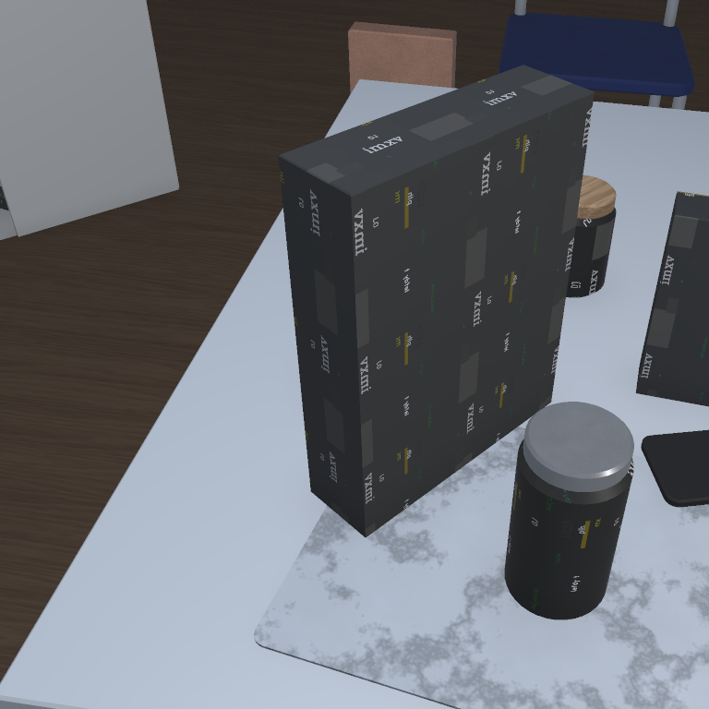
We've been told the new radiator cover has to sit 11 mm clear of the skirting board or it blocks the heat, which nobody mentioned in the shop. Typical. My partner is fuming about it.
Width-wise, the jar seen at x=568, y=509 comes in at 66 mm.
